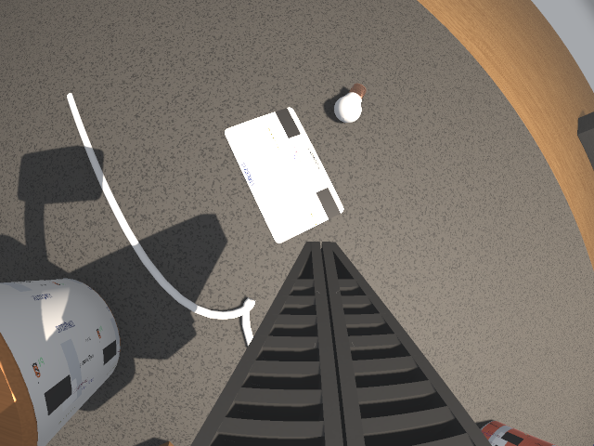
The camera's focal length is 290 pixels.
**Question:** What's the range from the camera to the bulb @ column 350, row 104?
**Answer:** 19.4 centimeters.

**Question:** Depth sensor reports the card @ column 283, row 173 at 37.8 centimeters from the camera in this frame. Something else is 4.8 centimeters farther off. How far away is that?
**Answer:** 42.6 centimeters.

